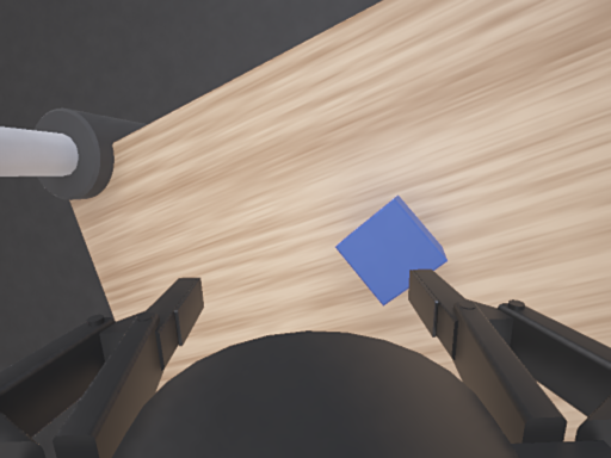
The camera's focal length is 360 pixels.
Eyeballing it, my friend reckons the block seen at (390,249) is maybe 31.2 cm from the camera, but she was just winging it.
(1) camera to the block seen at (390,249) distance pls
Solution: 24 cm
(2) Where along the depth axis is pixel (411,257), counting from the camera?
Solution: 23.6 cm
